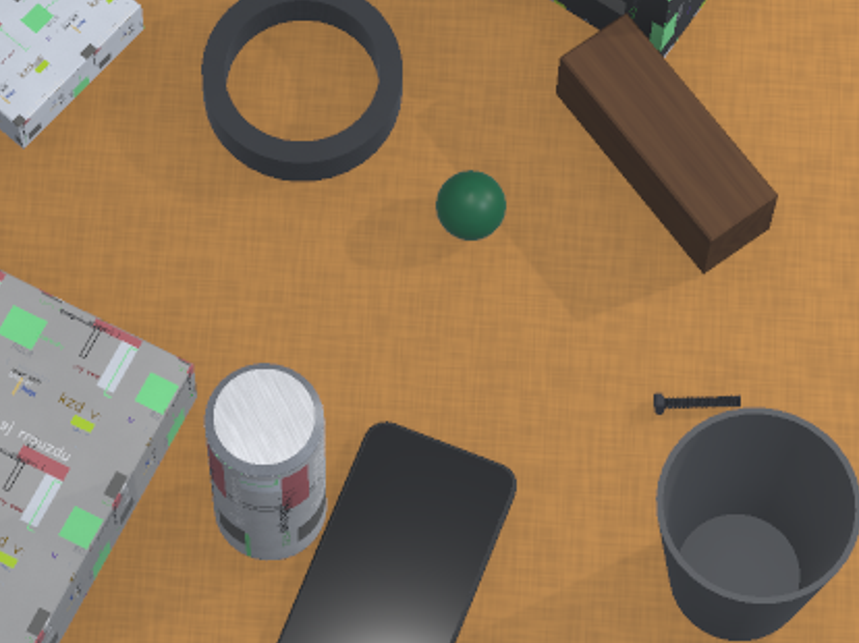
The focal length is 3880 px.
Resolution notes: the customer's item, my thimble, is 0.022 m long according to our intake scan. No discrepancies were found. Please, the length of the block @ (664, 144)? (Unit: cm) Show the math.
Depth: about 187.5 cm
Edge pixels: (583, 41), (748, 244)
Size in pixels = sqrt((748 - 583)^2 + (244 - 41)^2) = 262 px
Real size = depth * size in pixels / focal length = 187.5 * 262 / 3880 = 12.7 cm
